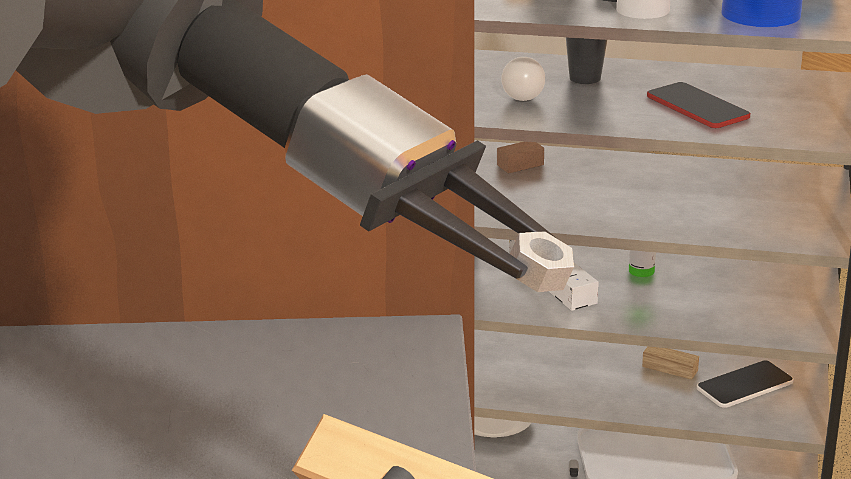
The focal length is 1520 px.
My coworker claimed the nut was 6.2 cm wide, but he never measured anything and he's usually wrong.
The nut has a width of 2.8 cm.
